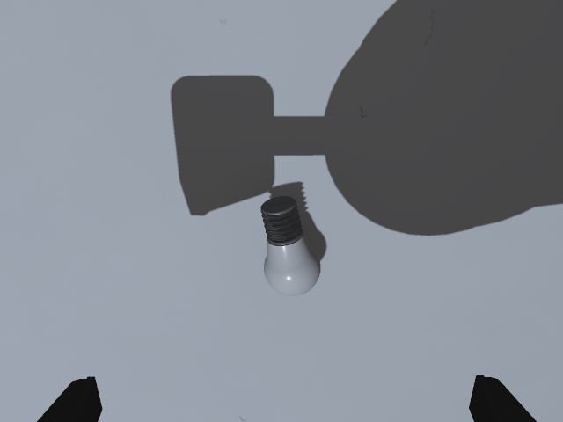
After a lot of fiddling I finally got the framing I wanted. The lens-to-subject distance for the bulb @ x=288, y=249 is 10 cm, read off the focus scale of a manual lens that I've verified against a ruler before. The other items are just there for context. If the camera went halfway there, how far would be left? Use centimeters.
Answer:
5 centimeters.
